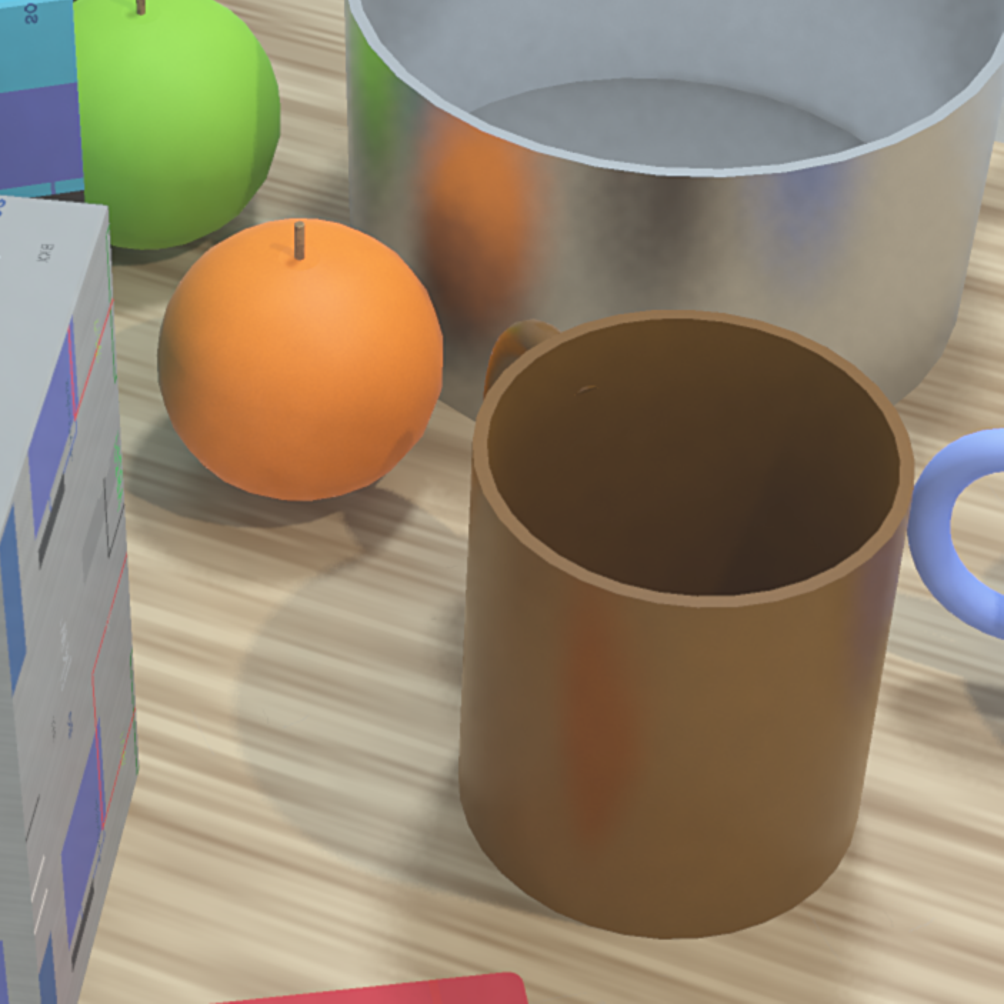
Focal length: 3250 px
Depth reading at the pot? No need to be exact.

around 94 cm

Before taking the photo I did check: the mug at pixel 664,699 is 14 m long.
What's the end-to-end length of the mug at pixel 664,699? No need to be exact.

14 m can't be right. It looks like about 14 cm.

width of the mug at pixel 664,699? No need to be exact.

around 9 cm

